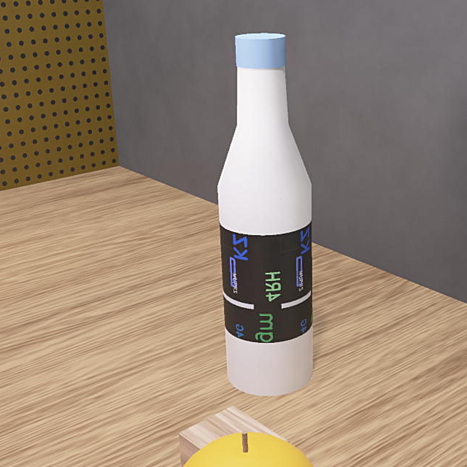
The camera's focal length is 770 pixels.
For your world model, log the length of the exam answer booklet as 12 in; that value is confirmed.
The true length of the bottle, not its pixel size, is 9.2 in.
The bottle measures 2.3 in across.
